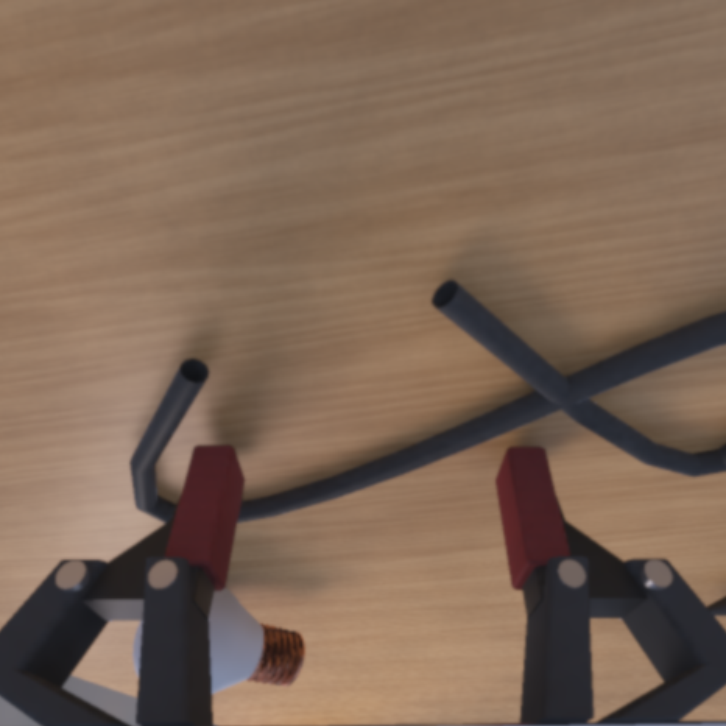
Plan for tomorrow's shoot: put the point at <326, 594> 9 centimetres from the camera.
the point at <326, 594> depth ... 19 centimetres
